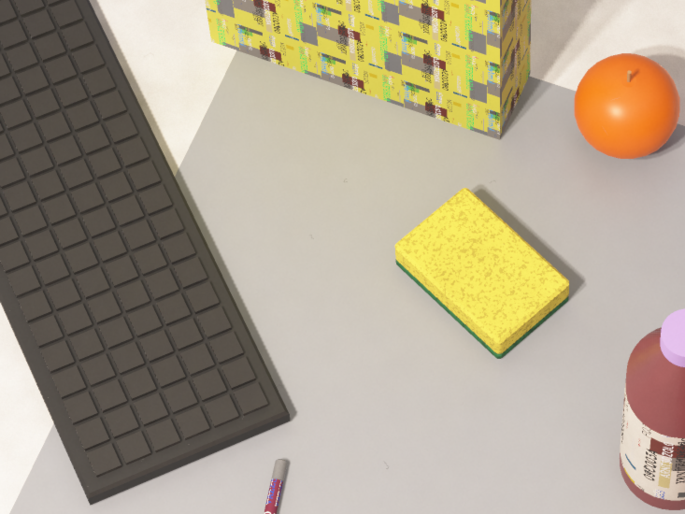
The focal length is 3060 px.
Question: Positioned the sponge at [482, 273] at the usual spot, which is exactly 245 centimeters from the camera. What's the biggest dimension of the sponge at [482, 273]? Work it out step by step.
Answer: Depth = 245.0 cm (from the question)
Edges: (425, 219), (539, 326)
Span in the image = sqrt((539 - 425)**2 + (326 - 219)**2) = 156 px
Physical span = depth * span in the image / focal length = 245.0 * 156 / 3060 = 12.5 cm
